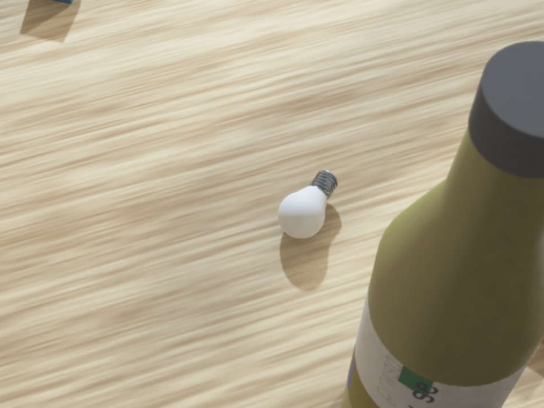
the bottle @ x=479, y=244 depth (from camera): 11 in
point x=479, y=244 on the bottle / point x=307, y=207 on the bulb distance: 8 in
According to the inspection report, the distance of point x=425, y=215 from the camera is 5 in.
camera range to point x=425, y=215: 5 in
